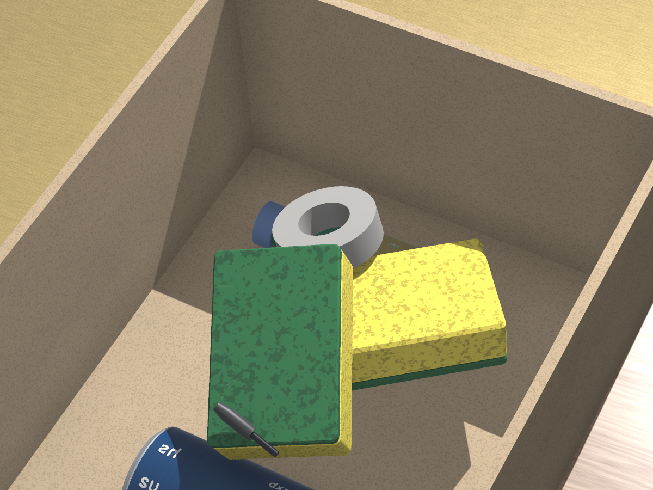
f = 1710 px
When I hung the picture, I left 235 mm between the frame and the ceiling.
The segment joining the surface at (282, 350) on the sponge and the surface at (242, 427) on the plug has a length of 49 mm.
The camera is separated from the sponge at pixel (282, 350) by 937 mm.
